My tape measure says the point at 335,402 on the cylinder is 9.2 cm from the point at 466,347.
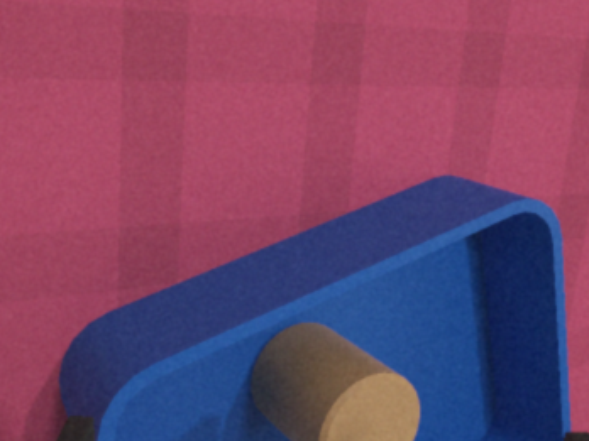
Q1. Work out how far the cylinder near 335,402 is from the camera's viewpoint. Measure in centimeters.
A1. roughly 20 cm

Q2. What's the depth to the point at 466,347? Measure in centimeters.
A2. roughly 27.7 cm

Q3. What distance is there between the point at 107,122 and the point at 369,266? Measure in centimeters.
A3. roughly 7.6 cm

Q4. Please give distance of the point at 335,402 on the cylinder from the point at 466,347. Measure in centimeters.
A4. 9.2 cm

